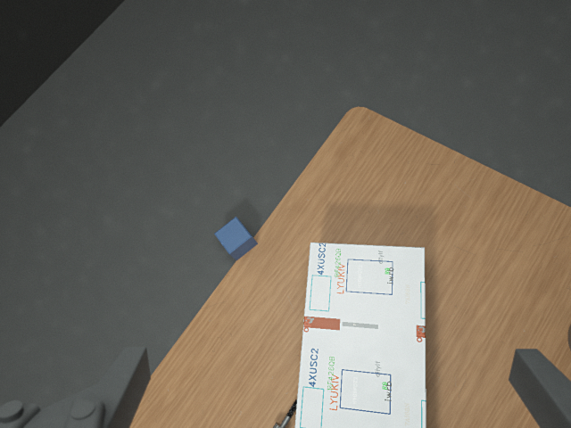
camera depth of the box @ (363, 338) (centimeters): 36.6
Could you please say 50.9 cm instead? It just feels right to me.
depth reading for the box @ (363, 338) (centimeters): 36.6
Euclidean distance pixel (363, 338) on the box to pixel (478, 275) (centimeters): 14.1
